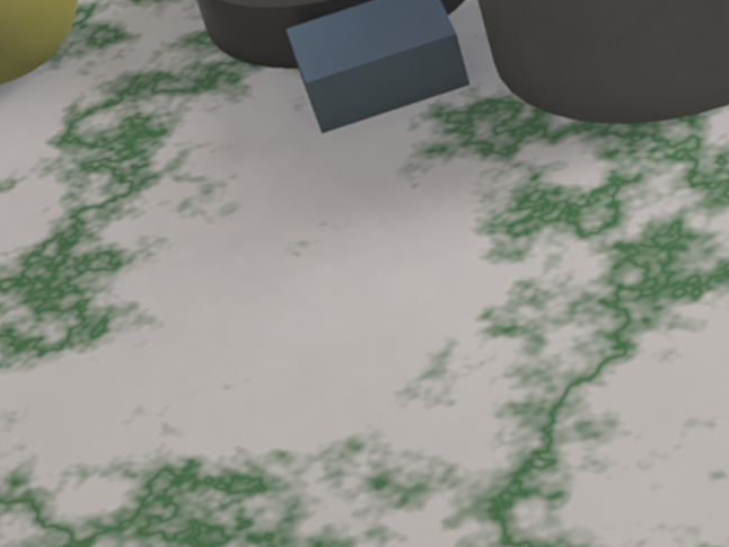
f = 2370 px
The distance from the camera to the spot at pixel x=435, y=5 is 74 centimeters.
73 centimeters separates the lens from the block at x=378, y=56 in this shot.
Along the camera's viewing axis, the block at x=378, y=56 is 73 centimeters out.
